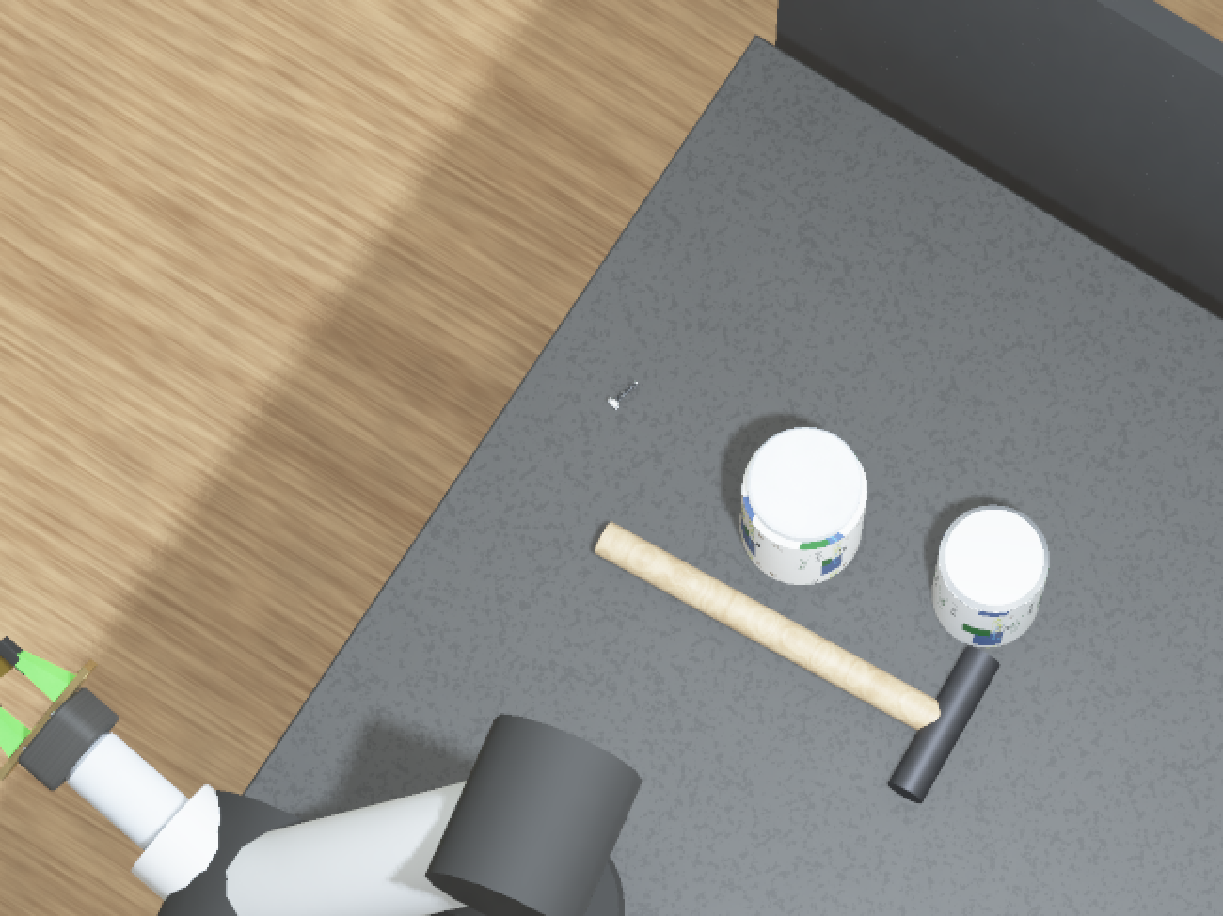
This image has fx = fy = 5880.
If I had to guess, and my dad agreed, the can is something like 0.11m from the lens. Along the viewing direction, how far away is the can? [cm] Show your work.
Actual size ≈ 7.2 cm
Edge pixels: (938, 566), (1043, 587)
Size in the image = √((1043 - 938)² + (587 - 566)²) = 107 px
Depth = focal length × actual size / size in the image = 5880 × 7.2 / 107 = 395.7 cm
